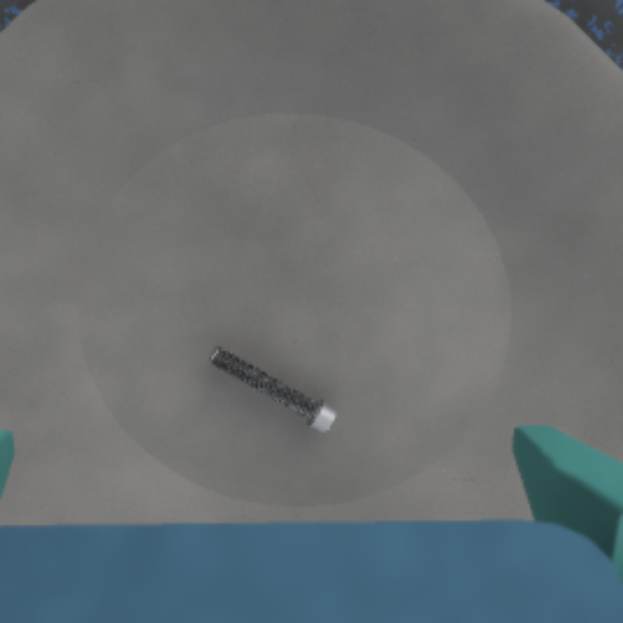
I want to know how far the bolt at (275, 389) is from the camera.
That's 251 mm.
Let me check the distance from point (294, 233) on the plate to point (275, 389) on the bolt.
Roughly 47 mm.
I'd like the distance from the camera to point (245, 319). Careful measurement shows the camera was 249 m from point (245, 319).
249 m can't be right. It looks like about 249 mm.
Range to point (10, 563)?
It's roughly 101 mm from the lens.
